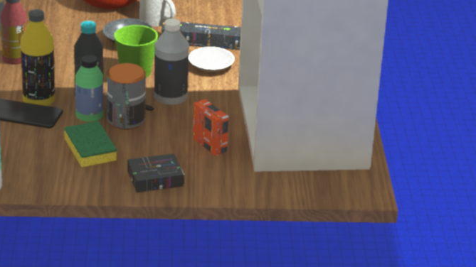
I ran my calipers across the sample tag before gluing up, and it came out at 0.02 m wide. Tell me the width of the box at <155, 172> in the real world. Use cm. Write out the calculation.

Depth: about 255.3 cm
Opposite edges: (129, 176), (181, 169)
Apparent size = sqrt((181 - 129)^2 + (176 - 169)^2) = 52 px
Focal length: about 1410 px
True size = depth * apparent size / focal length = 255.3 * 52 / 1410 = 9.4 cm
